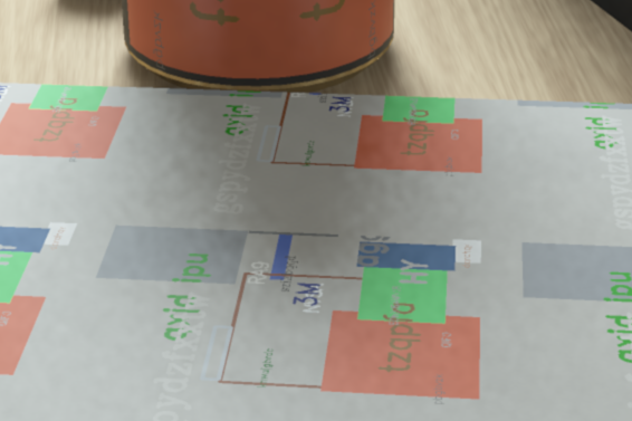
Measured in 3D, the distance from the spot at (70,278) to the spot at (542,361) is 0.08 m.
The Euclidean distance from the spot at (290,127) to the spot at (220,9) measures 0.055 m.
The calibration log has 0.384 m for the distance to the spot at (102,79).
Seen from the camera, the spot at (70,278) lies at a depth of 0.273 m.
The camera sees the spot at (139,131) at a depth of 0.318 m.
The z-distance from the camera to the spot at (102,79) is 0.384 m.
